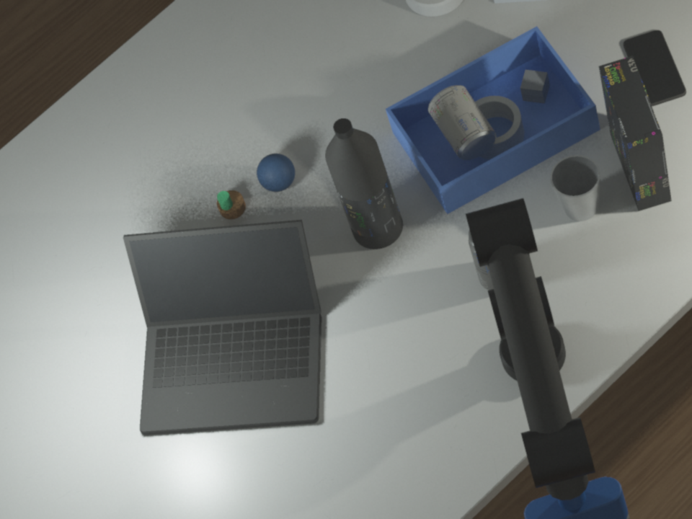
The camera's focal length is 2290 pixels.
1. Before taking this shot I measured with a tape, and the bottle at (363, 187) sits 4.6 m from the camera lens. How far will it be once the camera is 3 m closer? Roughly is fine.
1.6 m.
